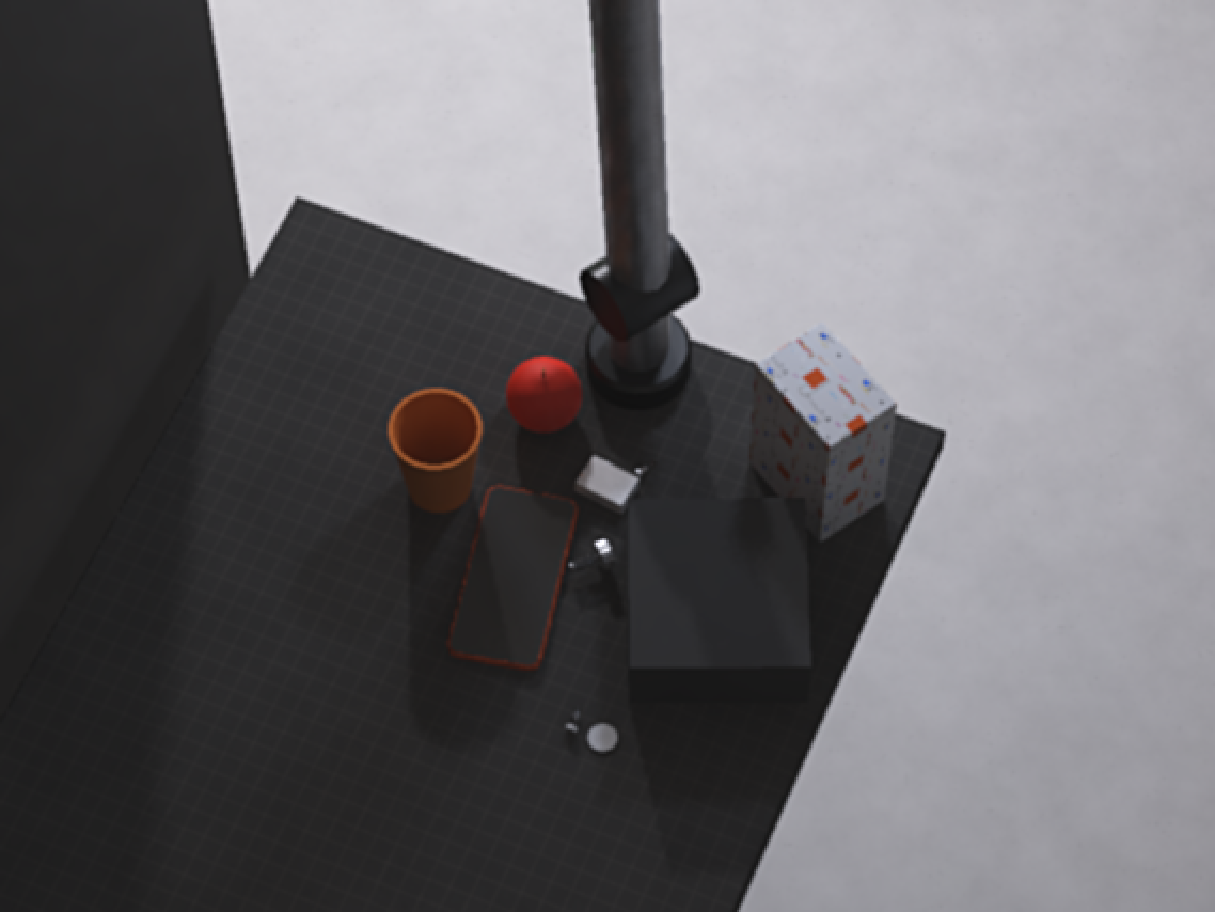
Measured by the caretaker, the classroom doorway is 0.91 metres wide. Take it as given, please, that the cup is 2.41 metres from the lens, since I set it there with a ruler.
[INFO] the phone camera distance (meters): 2.37
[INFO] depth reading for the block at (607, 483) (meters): 2.4
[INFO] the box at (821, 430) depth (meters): 2.3
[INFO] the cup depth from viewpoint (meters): 2.41
